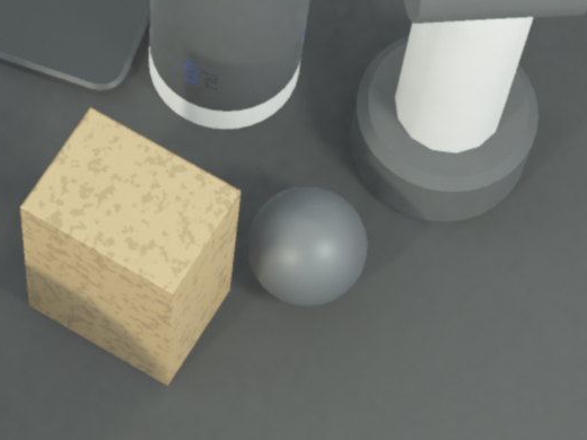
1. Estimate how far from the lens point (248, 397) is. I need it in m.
0.873 m.
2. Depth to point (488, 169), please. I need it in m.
0.879 m.
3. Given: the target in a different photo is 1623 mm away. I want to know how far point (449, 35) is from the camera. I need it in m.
0.805 m.
